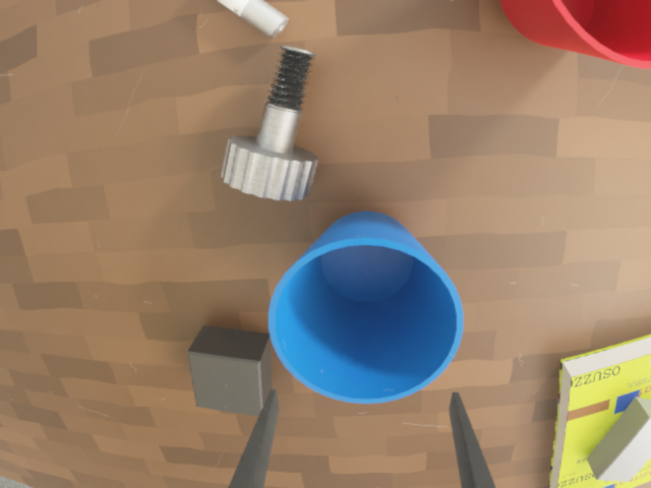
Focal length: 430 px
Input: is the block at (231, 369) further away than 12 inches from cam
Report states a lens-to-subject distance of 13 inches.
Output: yes
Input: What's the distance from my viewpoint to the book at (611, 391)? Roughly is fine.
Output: 13 inches
